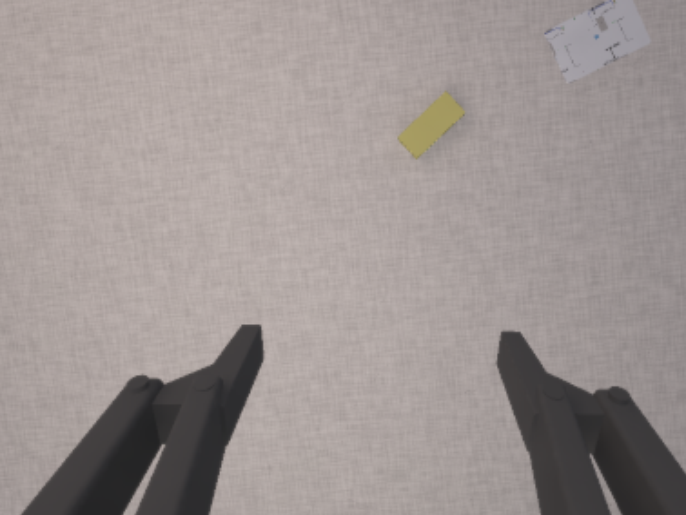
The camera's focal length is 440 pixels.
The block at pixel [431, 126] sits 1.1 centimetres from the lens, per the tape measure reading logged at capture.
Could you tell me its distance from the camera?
That 1.1 centimetres doesn't fit this picture. I'd estimate 38.8 centimetres.

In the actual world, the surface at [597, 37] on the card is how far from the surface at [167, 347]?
51.7 centimetres

